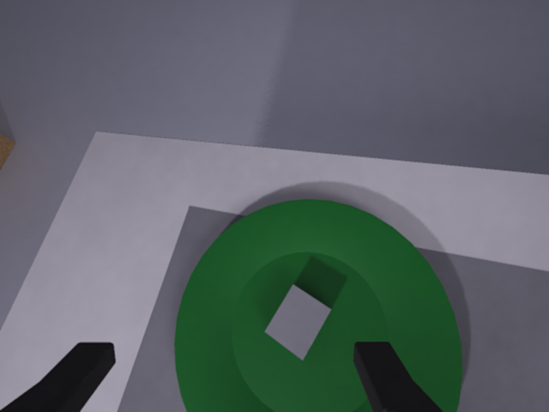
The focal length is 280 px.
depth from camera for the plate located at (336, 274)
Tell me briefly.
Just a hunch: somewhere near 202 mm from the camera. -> 267 mm, roughly.
